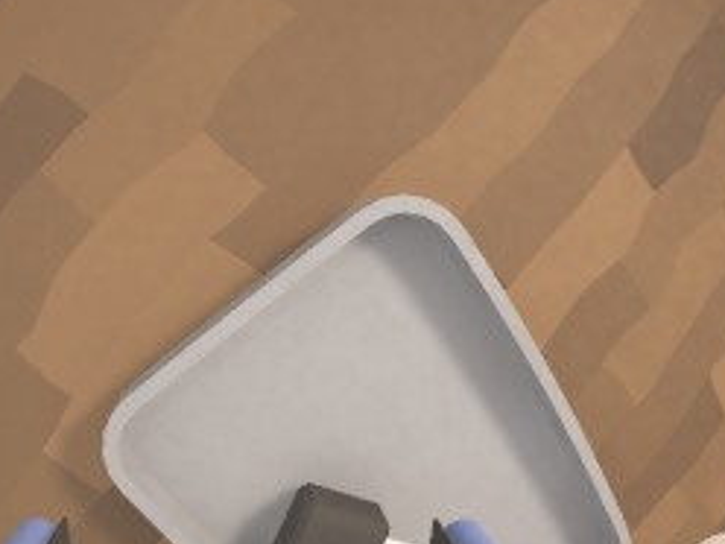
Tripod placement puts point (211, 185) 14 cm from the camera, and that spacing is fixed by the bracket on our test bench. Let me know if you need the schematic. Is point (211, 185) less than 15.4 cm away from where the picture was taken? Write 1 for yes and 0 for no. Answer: 1
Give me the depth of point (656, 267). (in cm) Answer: 17.3
